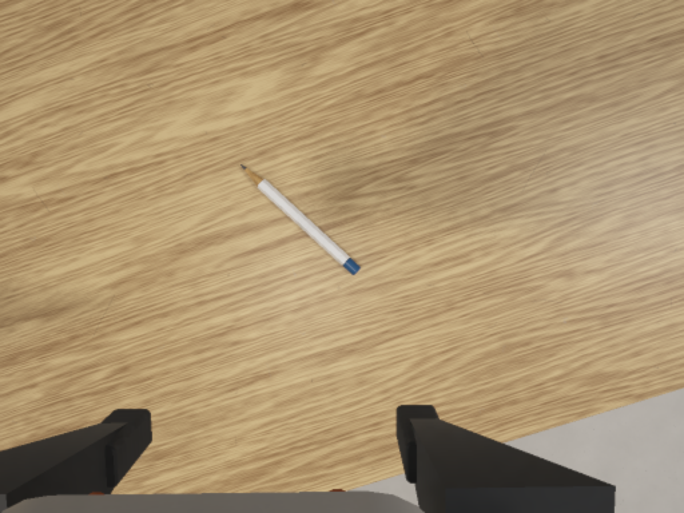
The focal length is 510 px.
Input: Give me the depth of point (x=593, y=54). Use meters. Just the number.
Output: 0.369
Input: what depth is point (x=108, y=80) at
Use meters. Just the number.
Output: 0.385
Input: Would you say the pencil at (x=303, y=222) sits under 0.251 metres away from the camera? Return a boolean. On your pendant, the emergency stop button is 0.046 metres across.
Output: False.
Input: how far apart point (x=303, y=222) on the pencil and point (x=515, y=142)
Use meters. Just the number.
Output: 0.167
